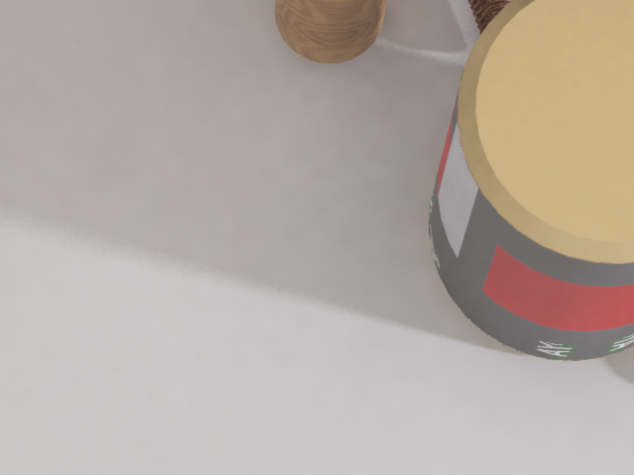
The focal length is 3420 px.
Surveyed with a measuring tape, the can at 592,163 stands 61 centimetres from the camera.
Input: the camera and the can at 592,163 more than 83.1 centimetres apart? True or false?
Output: False.
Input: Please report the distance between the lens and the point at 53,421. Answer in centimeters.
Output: 67.8
